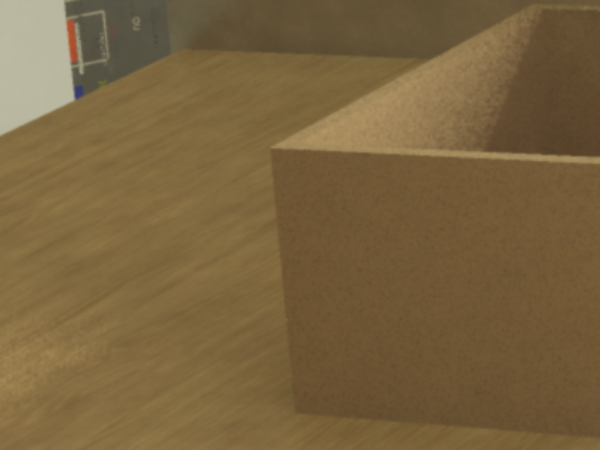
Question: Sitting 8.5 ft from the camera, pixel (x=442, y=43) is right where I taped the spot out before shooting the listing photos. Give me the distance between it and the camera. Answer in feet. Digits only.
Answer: 8.5

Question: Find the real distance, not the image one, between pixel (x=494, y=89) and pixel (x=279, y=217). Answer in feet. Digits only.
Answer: 0.7

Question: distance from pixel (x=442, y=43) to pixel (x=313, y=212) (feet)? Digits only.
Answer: 2.3

